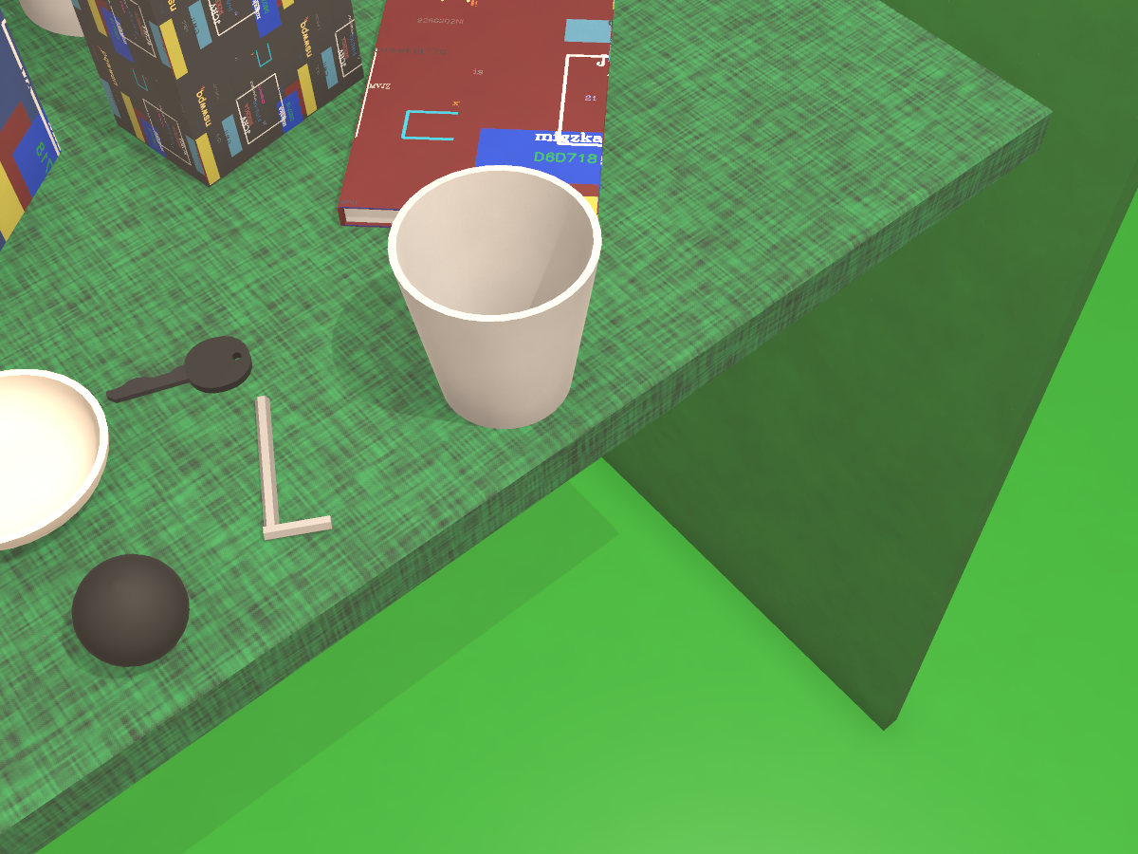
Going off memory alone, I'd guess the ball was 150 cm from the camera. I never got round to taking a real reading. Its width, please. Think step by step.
Depth ≈ 46.7 cm
Endpoints: (71, 610), (189, 610)
Span in pixels = 189 − 71 = 118 px
Focal length ≈ 1340 px
True span = depth × span in pixels ÷ focal length = 46.7 × 118 ÷ 1340 = 4.1 cm
